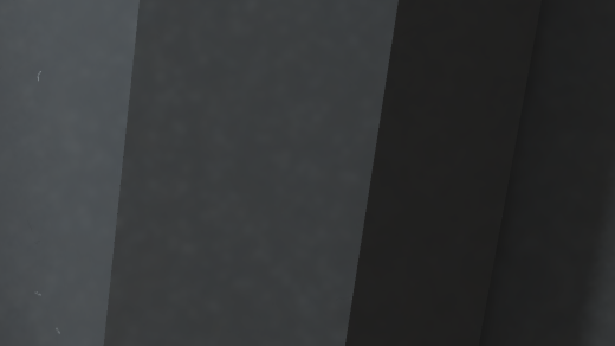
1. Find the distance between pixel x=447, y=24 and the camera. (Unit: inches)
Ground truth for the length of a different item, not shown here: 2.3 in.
14.7 in
